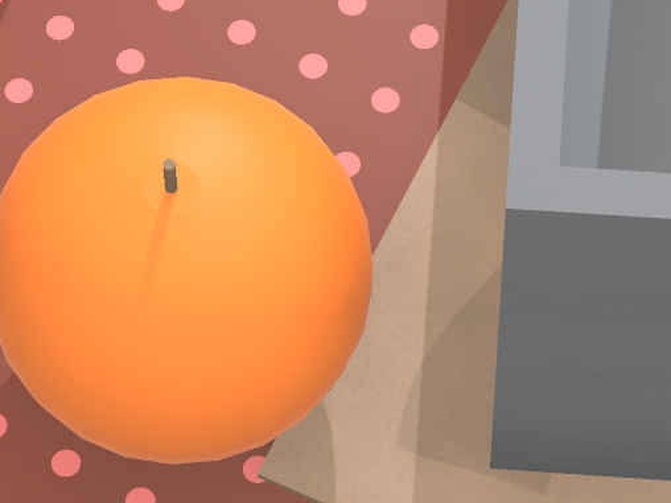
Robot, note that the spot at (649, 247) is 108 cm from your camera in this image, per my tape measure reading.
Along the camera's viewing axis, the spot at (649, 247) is 108 cm out.
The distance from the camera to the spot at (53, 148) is 116 cm.
